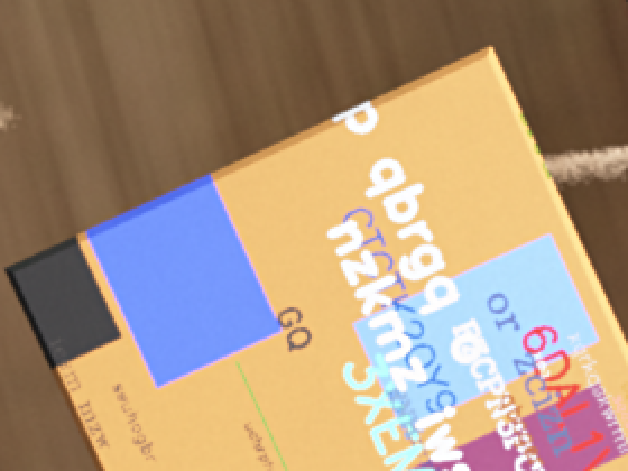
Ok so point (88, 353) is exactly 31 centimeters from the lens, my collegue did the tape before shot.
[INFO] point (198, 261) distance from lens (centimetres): 30.9
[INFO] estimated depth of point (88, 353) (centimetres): 31
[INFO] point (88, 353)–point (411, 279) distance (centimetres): 3.3
